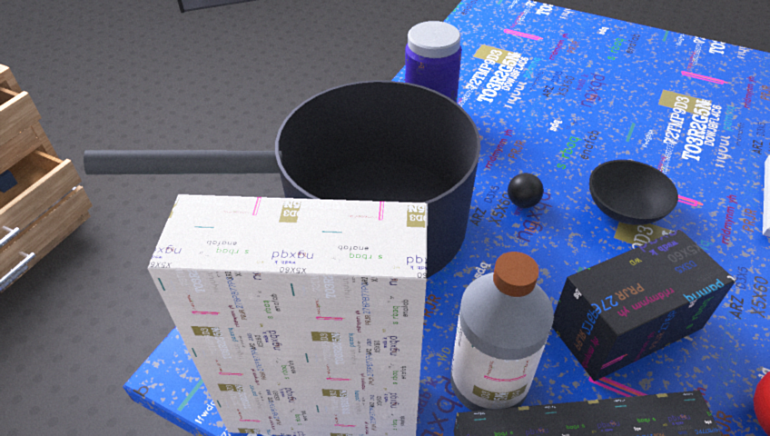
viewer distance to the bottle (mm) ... 418
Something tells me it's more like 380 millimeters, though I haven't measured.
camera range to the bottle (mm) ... 418
